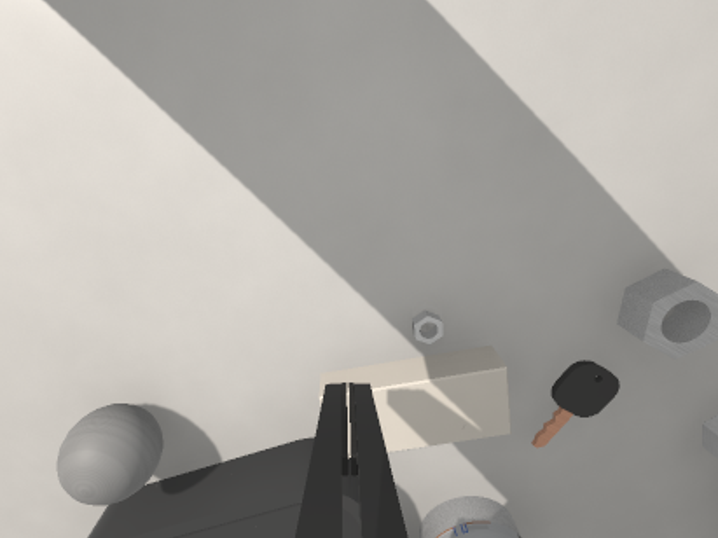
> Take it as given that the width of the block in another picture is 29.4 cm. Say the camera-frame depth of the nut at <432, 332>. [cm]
18.4
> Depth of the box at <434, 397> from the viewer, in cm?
17.5
